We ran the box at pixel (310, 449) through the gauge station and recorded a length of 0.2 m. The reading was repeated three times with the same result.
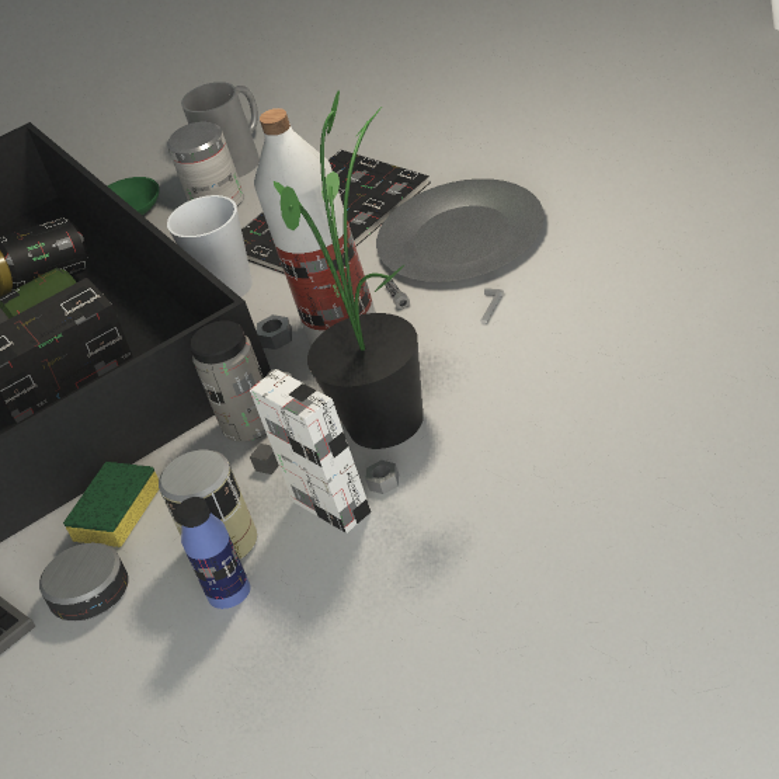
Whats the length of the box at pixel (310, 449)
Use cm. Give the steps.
True size = 20.0 cm (your figure)
No estimate is needed, so the answer is 20.0 cm.
